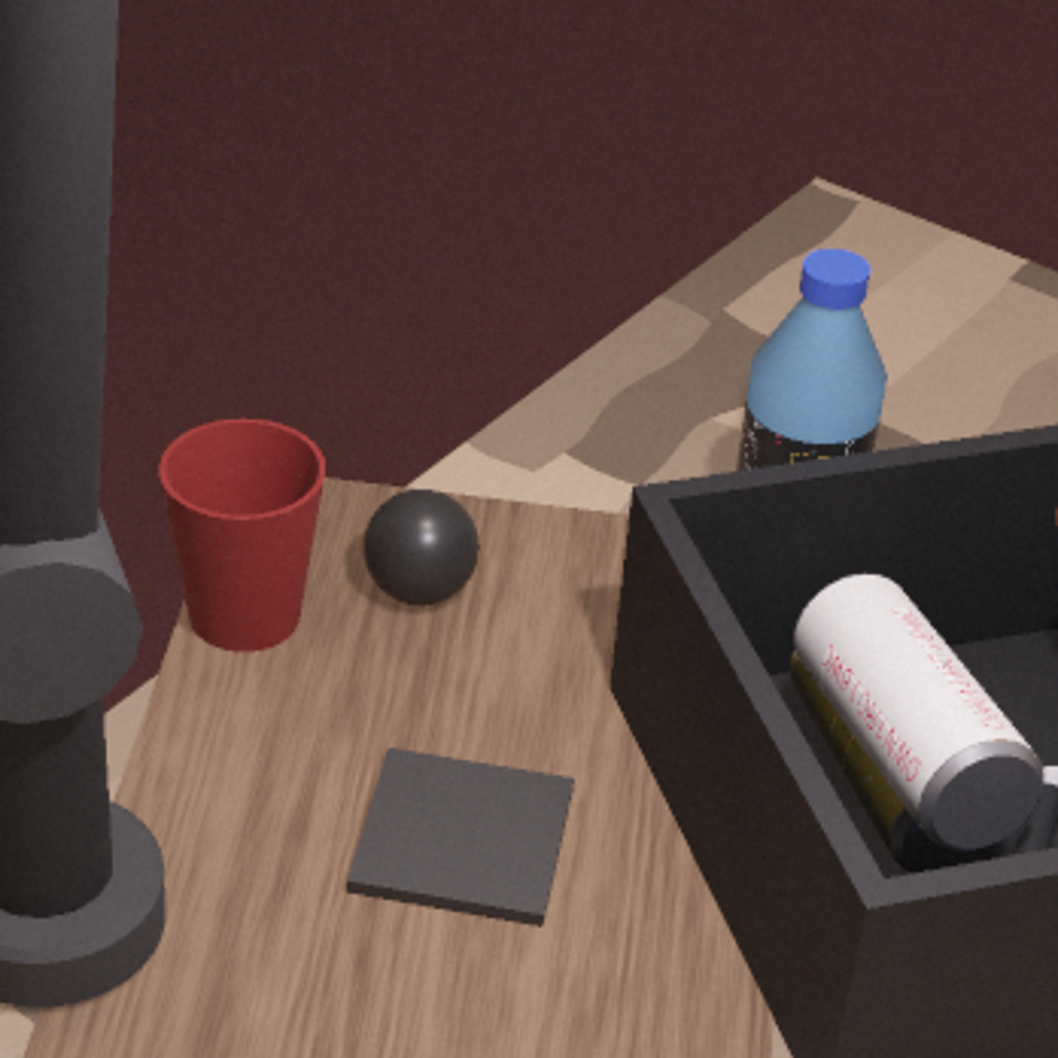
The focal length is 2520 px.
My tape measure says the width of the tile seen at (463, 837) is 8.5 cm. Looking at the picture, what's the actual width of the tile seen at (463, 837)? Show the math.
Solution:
True size ≈ 8.5 cm, as given
Answer: 8.5 cm
